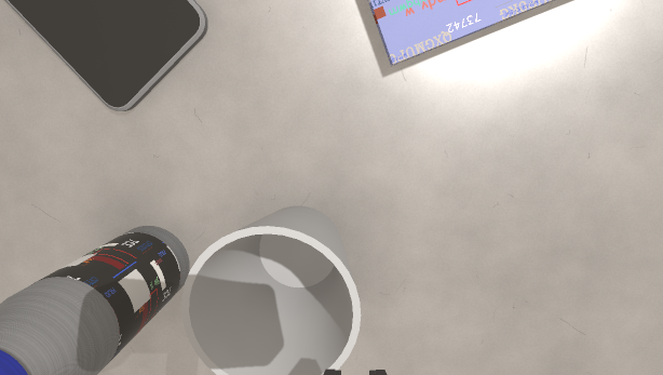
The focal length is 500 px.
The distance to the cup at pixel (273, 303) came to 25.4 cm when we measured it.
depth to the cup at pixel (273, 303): 25.4 cm.
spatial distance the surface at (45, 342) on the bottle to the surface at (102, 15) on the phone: 16.2 cm.
